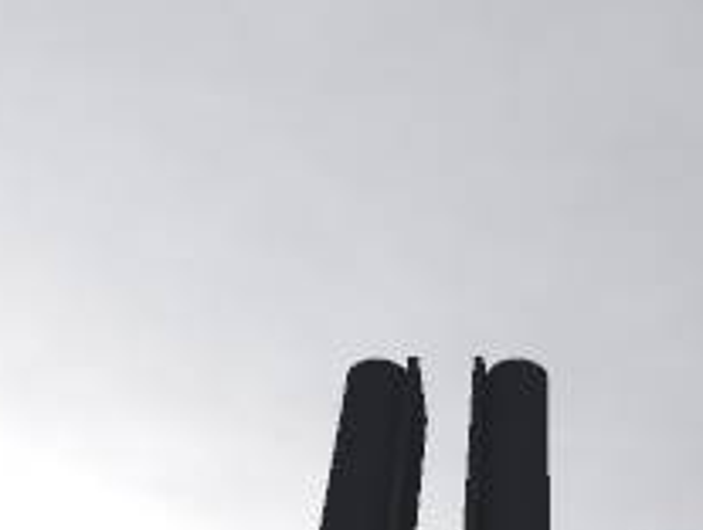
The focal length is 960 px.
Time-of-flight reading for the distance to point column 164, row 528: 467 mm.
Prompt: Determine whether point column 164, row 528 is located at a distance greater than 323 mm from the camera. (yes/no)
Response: yes

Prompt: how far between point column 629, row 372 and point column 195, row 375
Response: 165 mm

